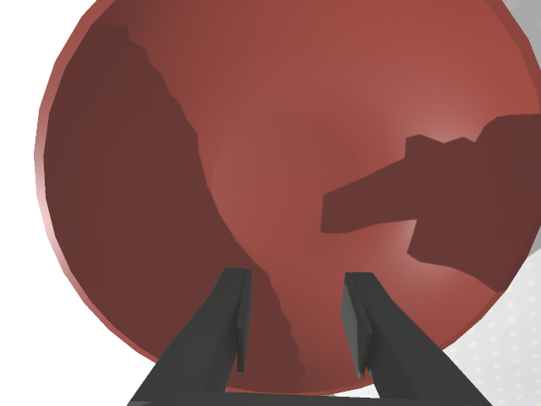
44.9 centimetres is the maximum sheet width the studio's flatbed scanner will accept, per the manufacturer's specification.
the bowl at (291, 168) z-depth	14 centimetres
